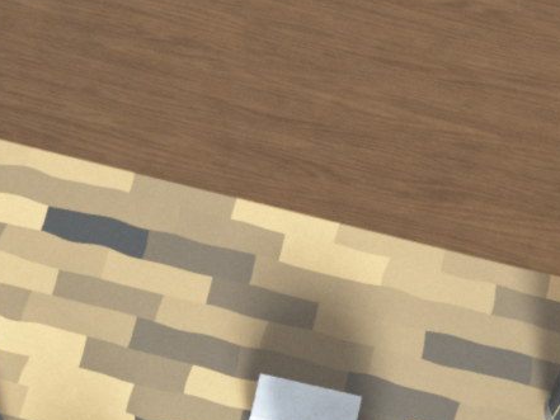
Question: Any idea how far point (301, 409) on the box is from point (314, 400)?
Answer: 0.01 meters.

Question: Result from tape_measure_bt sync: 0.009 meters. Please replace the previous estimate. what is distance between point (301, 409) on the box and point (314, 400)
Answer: 0.009 meters.

